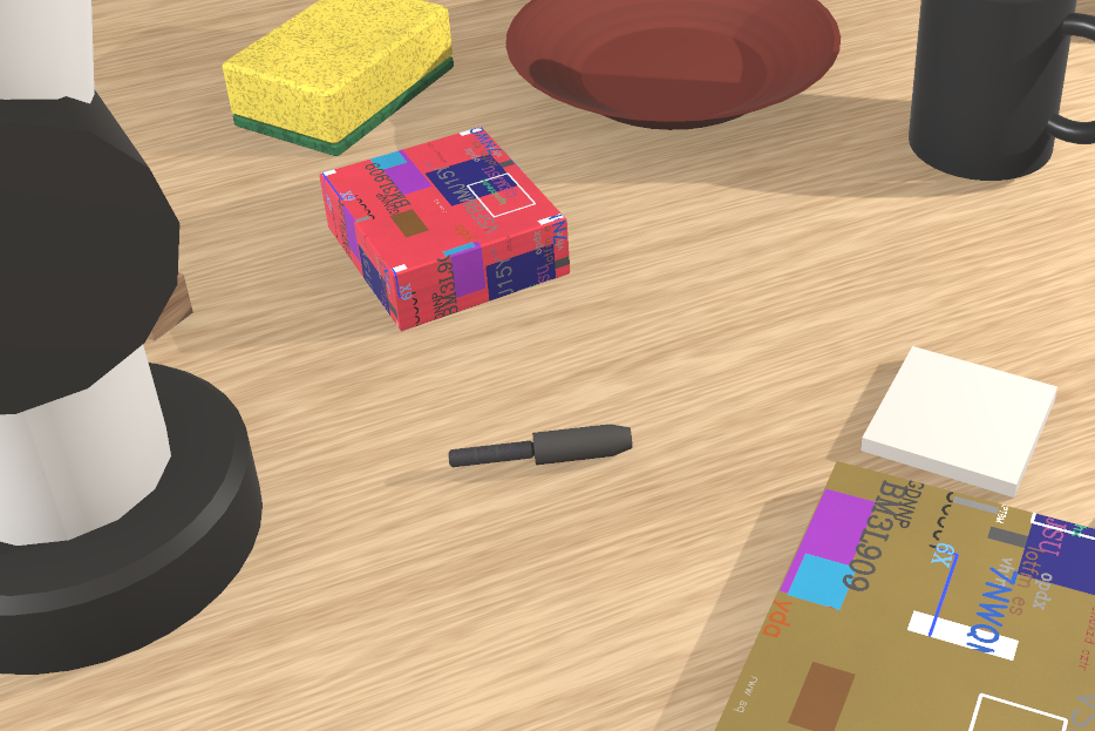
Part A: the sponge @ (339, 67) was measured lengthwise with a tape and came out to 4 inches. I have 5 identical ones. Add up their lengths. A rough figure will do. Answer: 20 inches
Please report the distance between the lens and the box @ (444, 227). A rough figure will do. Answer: About 23 inches
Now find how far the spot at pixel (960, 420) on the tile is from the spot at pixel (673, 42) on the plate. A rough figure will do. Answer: About 11 inches
